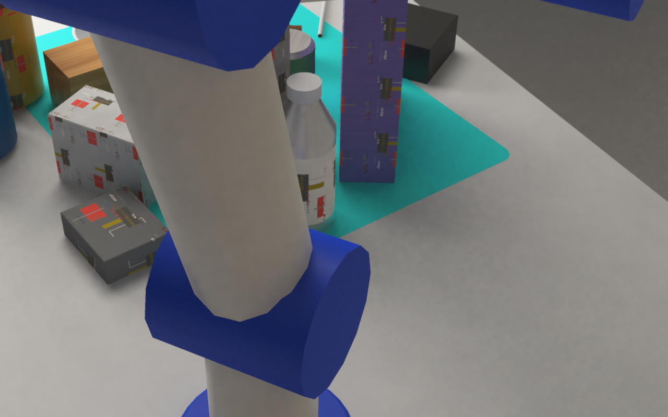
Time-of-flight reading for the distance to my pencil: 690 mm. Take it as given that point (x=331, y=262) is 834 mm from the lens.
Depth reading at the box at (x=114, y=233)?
1258 mm.
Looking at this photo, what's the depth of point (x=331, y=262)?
834 mm.
